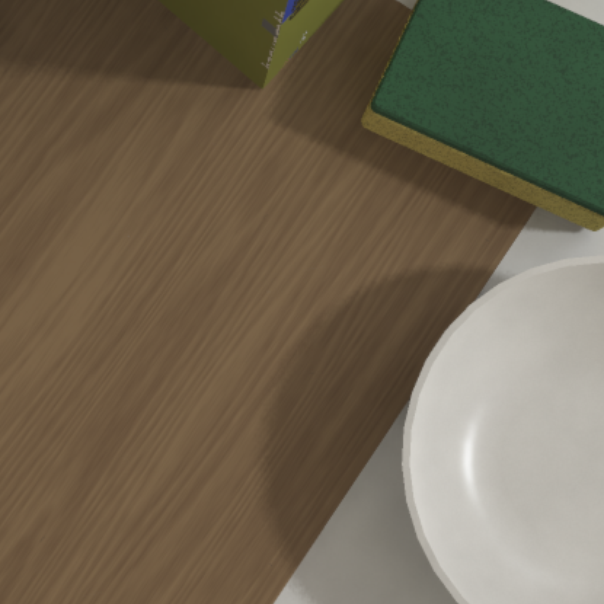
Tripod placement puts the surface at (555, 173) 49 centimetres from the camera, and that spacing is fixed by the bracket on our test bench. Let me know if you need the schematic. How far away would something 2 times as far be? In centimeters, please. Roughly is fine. That would be 98 centimetres.
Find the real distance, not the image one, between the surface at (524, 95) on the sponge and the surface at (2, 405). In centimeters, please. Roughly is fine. The segment joining the surface at (524, 95) on the sponge and the surface at (2, 405) has a length of 25 centimetres.
